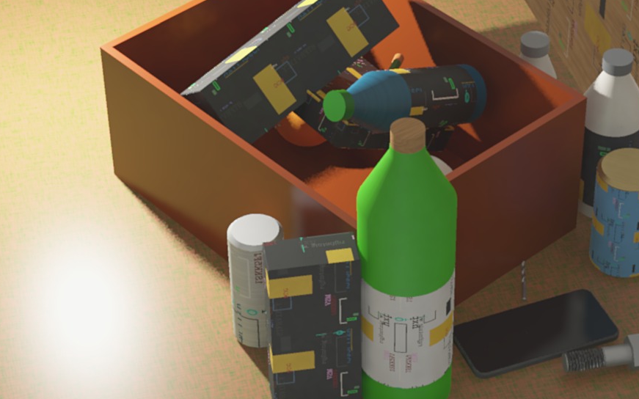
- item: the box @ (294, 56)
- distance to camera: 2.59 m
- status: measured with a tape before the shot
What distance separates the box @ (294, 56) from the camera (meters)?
2.59 m

